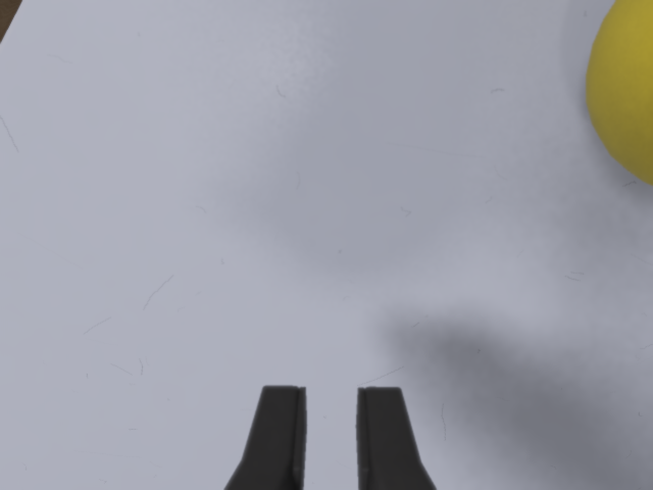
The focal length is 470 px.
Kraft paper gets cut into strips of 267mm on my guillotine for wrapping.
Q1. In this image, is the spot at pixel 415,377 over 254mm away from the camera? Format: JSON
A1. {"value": false}

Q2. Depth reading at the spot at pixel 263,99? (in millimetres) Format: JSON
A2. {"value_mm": 153}

